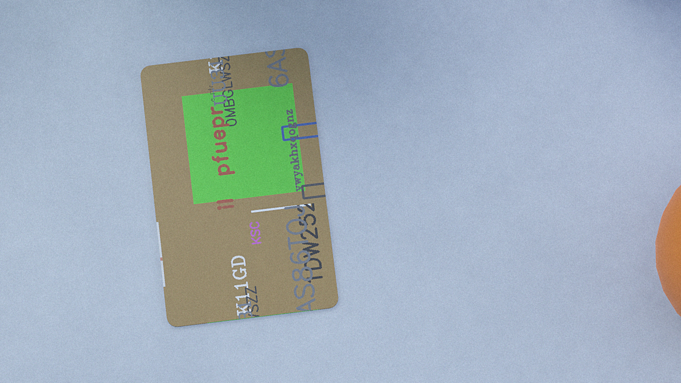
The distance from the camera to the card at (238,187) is 89 cm.
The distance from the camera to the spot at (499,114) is 89.6 cm.
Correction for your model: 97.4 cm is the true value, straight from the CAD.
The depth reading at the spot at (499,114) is 97.4 cm.
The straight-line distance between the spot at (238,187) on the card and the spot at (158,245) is 3.4 cm.
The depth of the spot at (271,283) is 95.9 cm.
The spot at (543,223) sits 96.4 cm from the camera.
